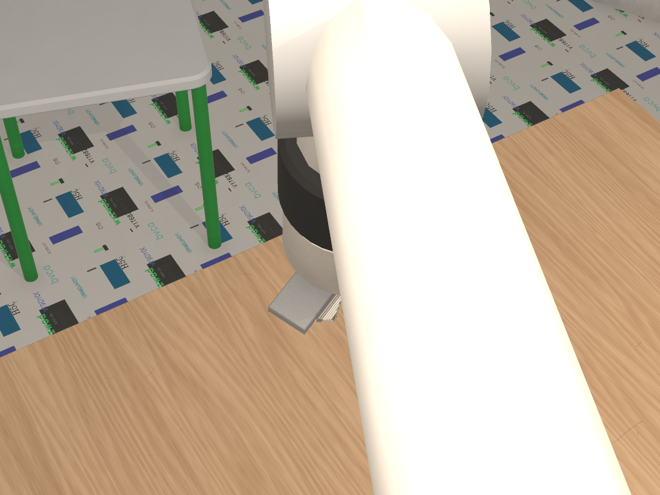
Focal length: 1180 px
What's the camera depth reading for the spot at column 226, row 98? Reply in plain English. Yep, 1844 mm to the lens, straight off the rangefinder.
Measured from the camera, the spot at column 226, row 98 is 1844 mm away.

